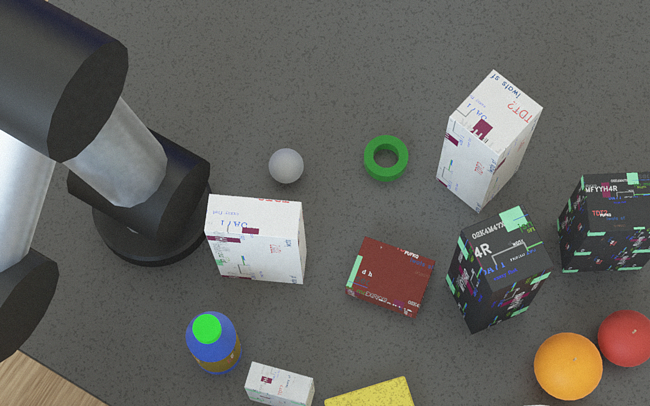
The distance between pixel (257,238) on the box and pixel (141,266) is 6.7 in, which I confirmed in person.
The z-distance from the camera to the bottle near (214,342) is 36.8 in.
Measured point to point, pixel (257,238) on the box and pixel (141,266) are 6.7 in apart.
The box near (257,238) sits 35.9 in from the camera.
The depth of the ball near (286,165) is 40.9 in.
